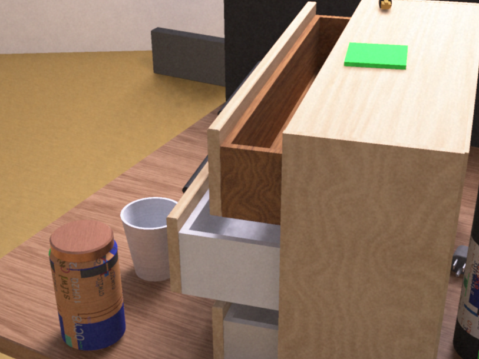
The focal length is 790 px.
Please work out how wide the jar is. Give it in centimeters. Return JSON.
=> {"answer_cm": 7.7}
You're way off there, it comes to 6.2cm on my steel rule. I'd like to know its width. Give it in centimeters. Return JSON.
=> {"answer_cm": 6.2}
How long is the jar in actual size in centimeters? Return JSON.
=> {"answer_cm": 12.6}
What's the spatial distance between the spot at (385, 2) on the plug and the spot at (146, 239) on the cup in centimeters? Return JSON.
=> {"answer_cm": 35.1}
